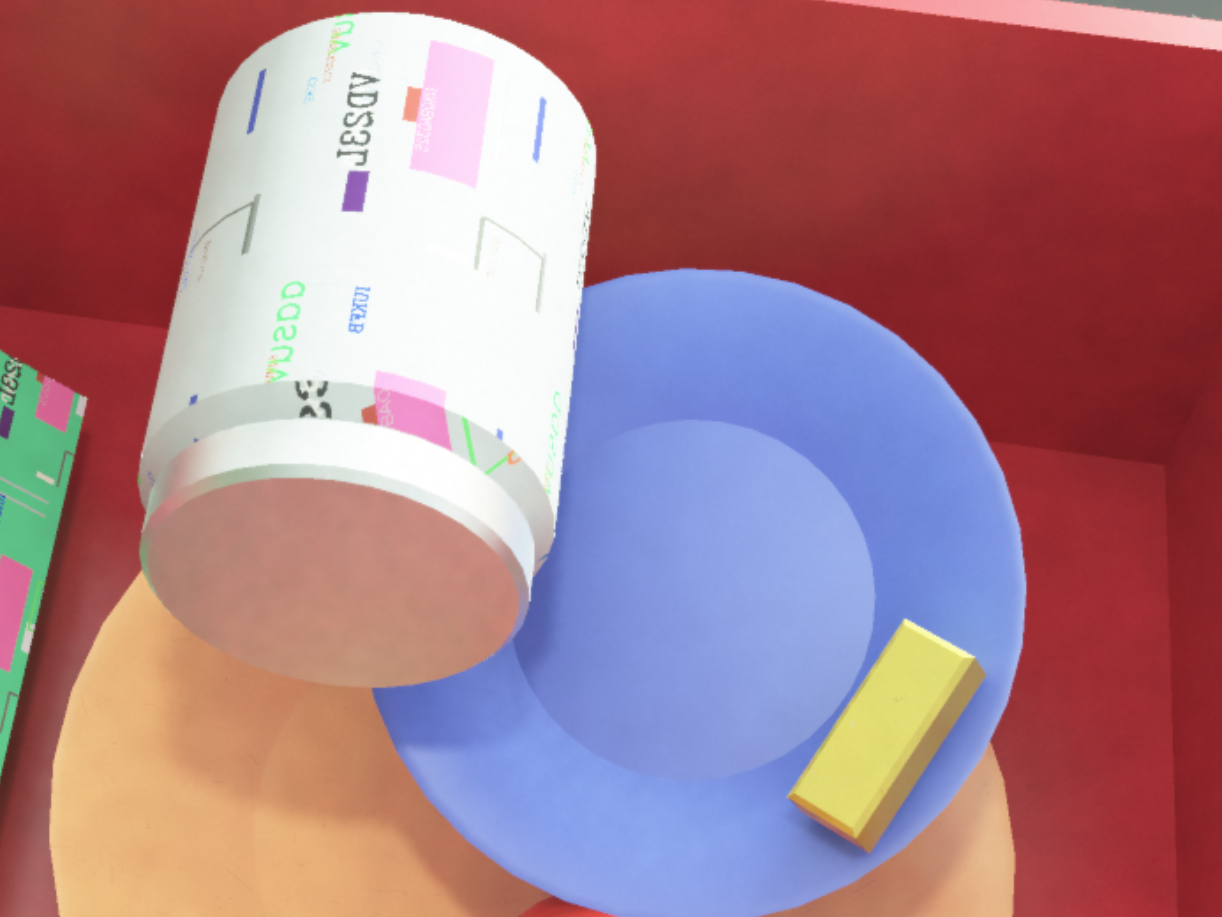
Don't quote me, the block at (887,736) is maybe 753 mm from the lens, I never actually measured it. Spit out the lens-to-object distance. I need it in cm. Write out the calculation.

Physical size ≈ 2.1 cm
Opposite edges: (847, 707), (928, 761)
Apparent size = √((928 − 847)² + (761 − 707)²) = 97 px
Focal length ≈ 2810 px
Distance = focal length × physical size ÷ apparent size = 2810 × 2.1 ÷ 97 = 60.8 cm
